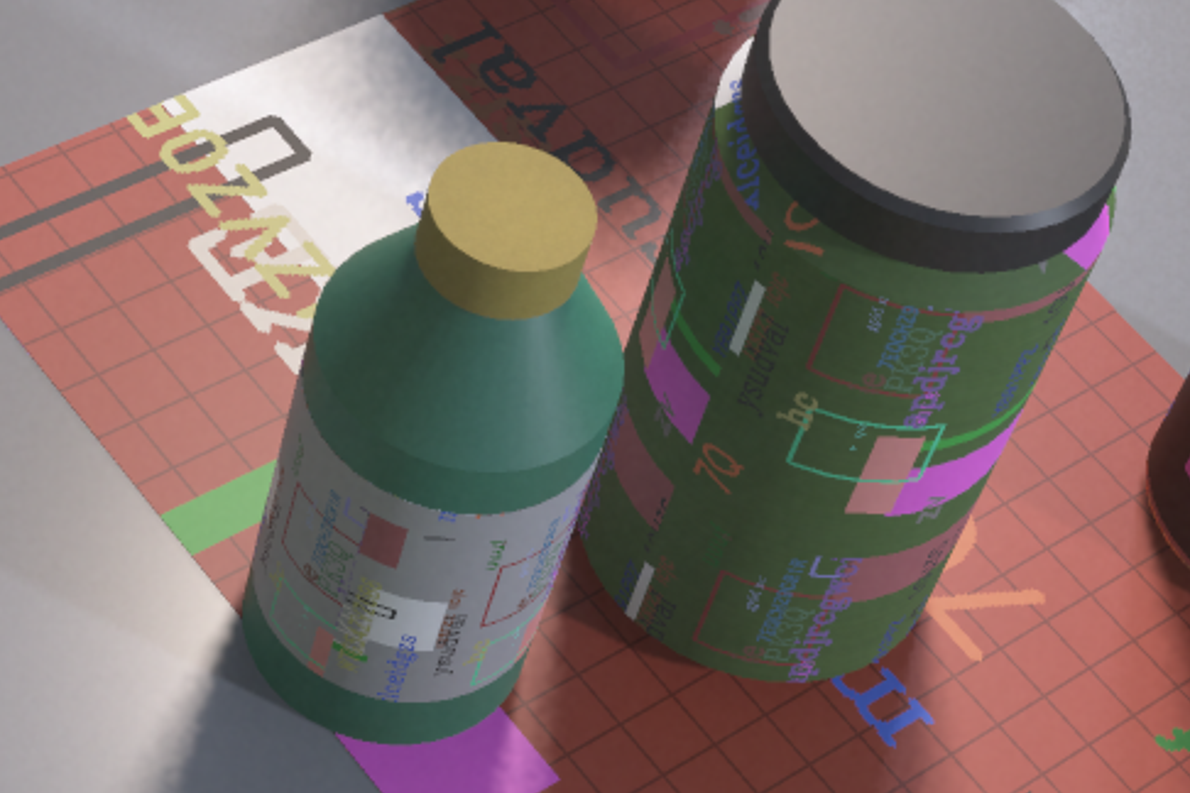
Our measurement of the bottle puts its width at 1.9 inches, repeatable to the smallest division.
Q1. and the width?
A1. 1.9 inches.

